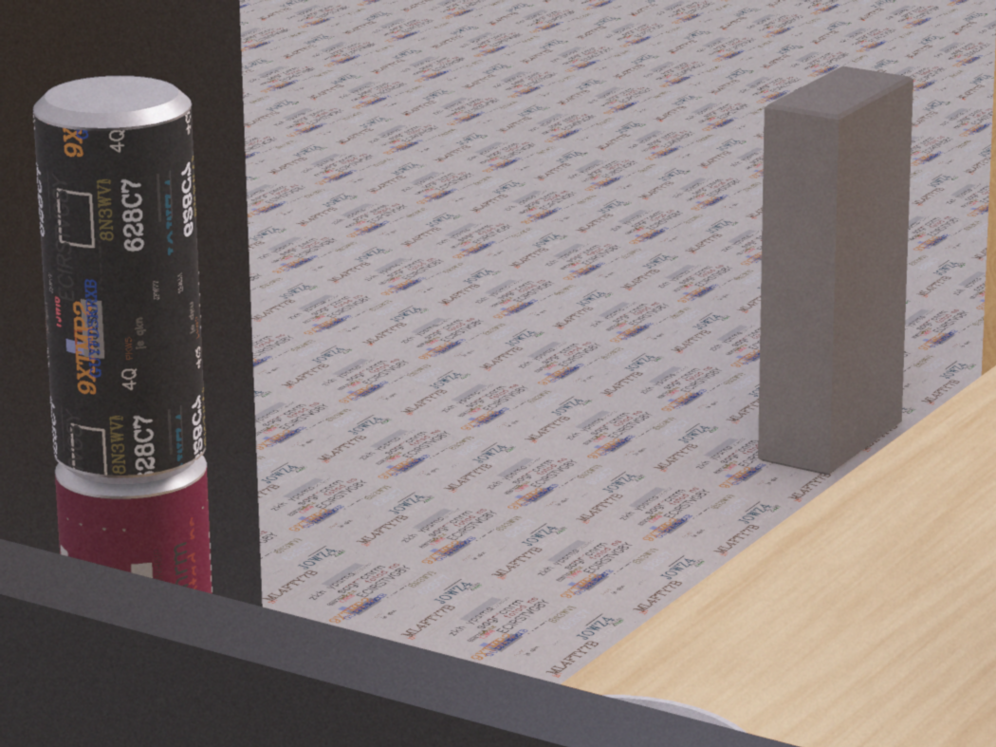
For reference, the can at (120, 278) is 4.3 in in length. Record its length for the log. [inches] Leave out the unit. 4.3
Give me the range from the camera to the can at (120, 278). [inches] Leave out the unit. 35.5
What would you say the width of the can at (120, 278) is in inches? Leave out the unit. 1.6
